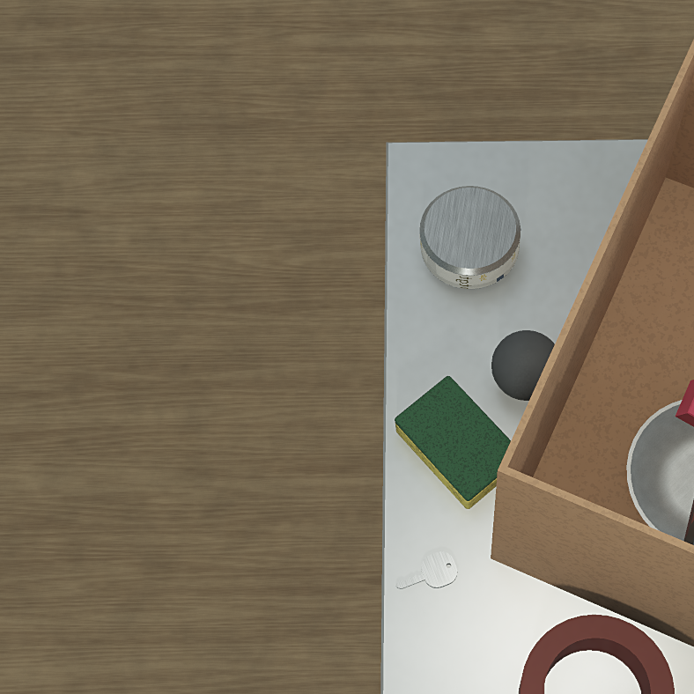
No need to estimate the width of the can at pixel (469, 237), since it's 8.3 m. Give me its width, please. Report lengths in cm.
About 8.3 cm, going by the photo. Is 8.3 m a typo?

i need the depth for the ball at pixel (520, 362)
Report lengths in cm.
about 104.9 cm

